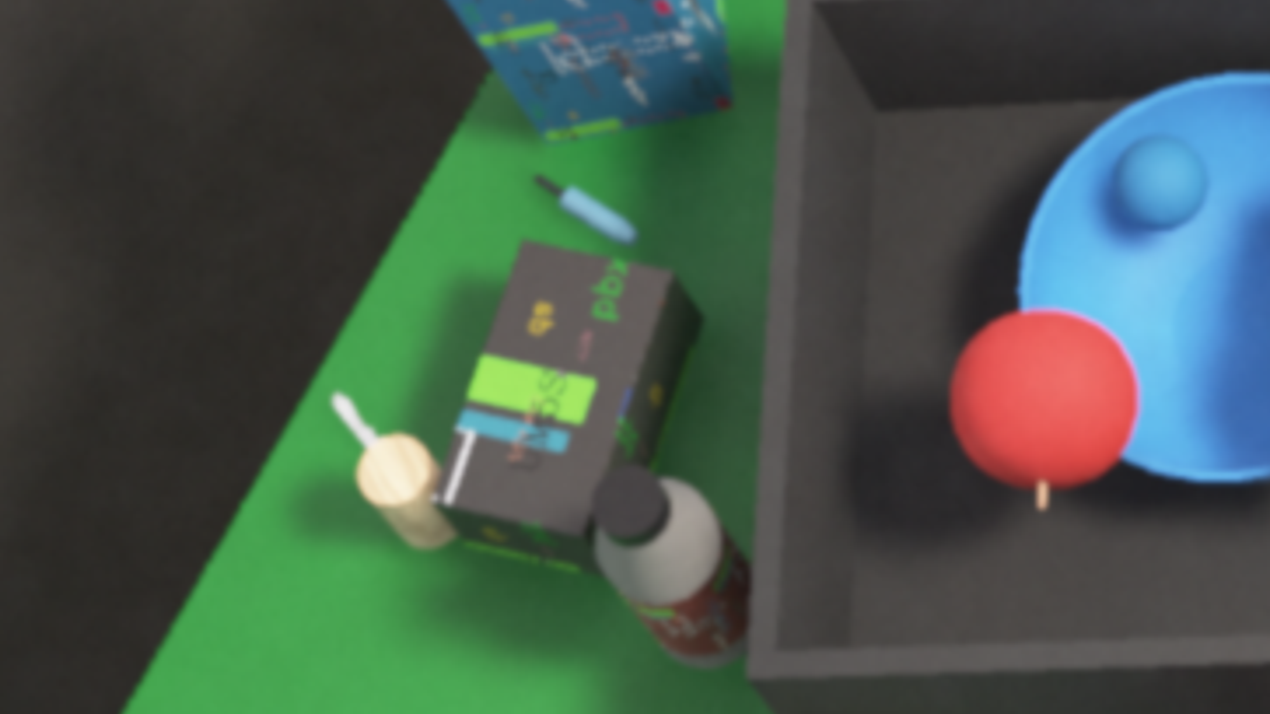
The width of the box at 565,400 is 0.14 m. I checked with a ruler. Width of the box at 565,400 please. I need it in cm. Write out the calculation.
Physical span = 14.0 cm (from the question)
So the width is 14.0 cm.
